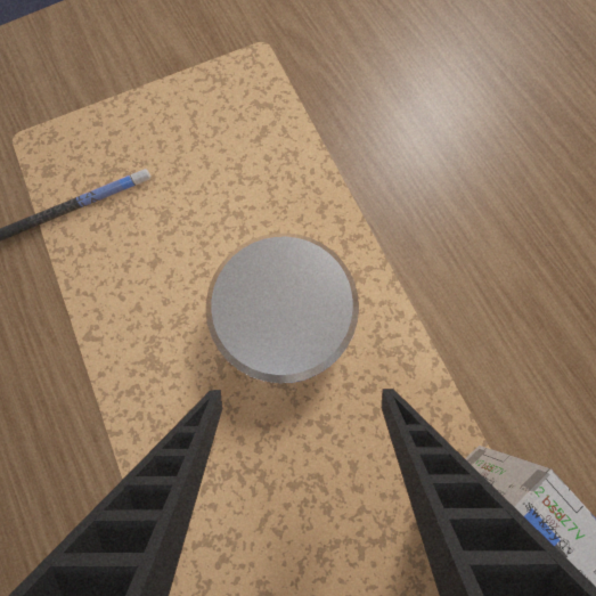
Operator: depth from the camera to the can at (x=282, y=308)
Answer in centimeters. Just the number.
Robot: 19.9
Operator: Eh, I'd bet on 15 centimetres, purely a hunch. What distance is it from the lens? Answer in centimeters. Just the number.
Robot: 19.9
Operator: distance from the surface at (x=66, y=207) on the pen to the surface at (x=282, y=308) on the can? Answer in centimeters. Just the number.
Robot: 16.5
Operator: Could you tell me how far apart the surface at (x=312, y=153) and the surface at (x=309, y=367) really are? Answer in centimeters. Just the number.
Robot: 15.5
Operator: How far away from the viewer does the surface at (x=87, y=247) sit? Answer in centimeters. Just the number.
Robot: 24.4
